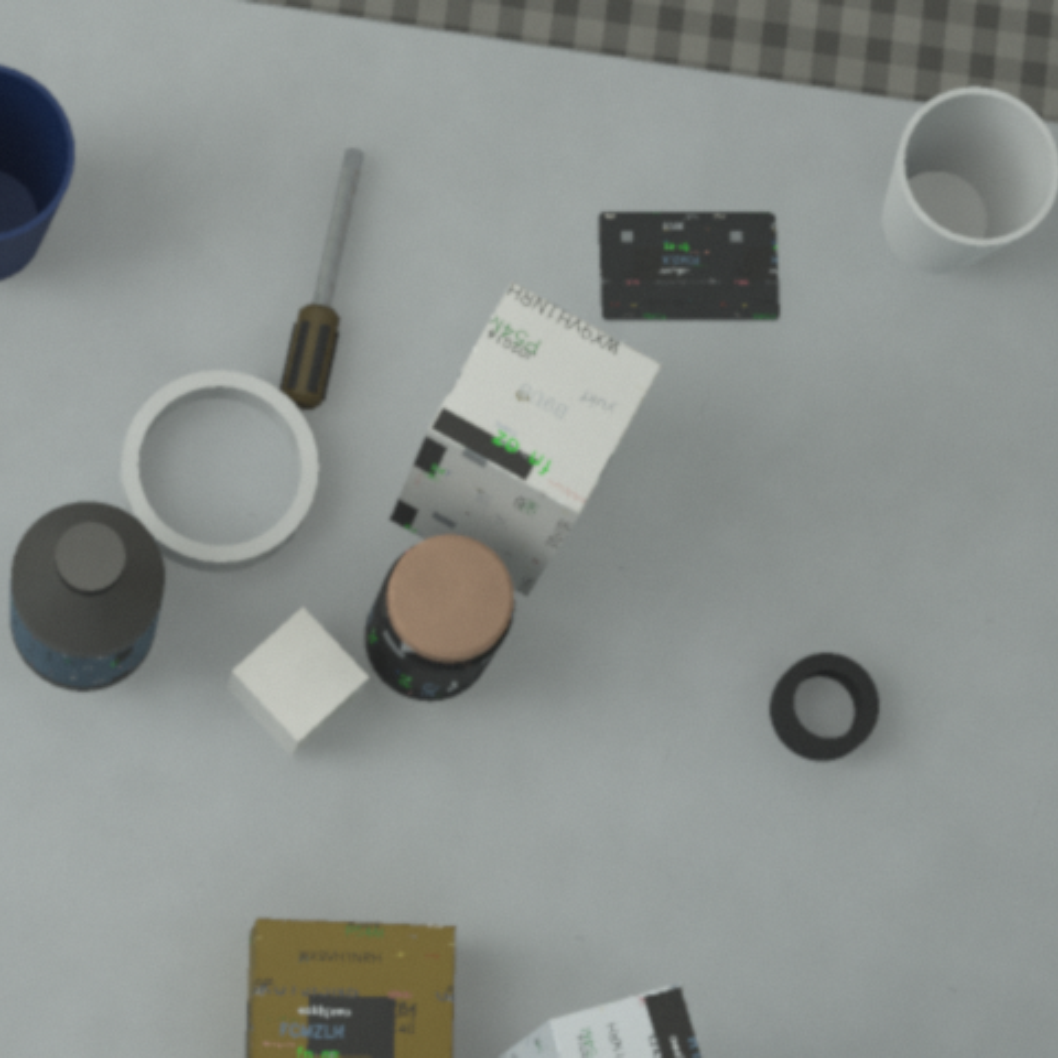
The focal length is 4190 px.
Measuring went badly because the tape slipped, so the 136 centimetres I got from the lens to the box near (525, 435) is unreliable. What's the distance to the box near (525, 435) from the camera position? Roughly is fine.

179 centimetres

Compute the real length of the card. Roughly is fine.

9 centimetres

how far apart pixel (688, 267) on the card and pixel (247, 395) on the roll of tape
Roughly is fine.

22 centimetres

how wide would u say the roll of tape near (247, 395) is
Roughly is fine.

9 centimetres

